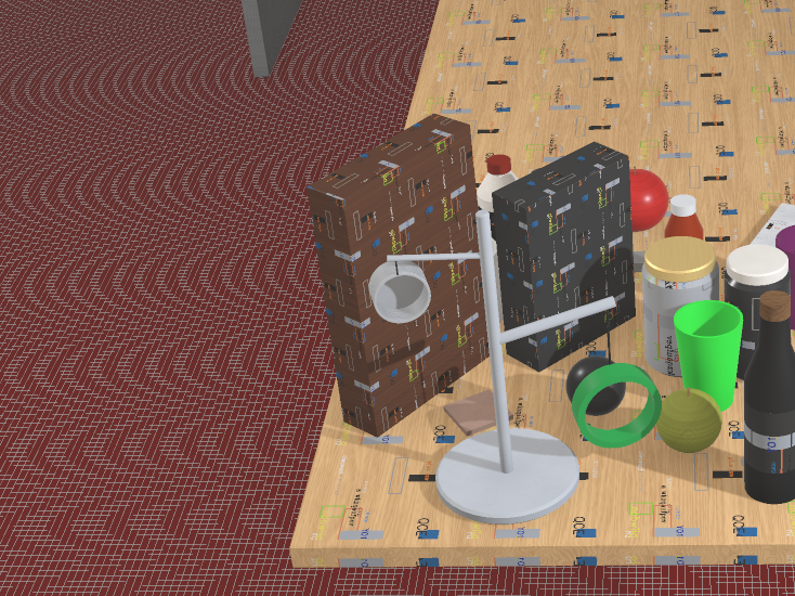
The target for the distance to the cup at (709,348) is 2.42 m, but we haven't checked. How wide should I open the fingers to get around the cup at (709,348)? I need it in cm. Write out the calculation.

Distance from the camera ≈ 190.3 cm
Opposite edges: (678, 350), (737, 358)
Apparent size = √((737 - 678)² + (358 - 350)²) = 60 px
Focal length ≈ 1760 px
True size = distance from the camera × apparent size / focal length = 190.3 × 60 / 1760 = 6.5 cm
